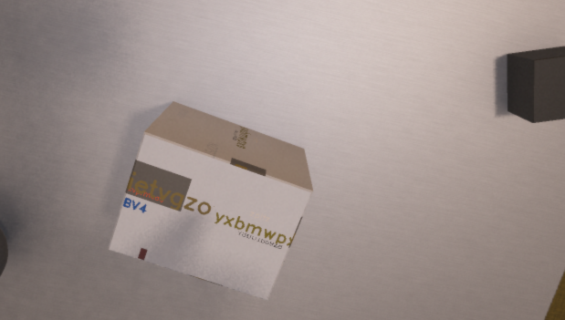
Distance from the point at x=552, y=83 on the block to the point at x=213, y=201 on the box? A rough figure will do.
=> 0.18 meters.
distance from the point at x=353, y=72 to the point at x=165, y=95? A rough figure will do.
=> 0.11 meters.
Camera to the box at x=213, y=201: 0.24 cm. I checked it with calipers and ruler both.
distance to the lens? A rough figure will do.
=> 0.24 cm can't be right. It looks like about 0.24 meters.
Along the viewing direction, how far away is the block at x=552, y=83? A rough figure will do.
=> 0.28 meters.
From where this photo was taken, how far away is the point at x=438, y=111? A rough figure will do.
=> 0.31 meters.
